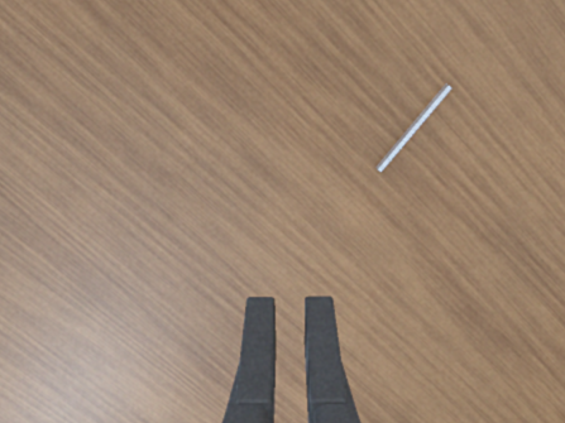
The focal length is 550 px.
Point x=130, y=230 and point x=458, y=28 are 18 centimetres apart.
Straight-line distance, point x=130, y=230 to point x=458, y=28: 18 centimetres.
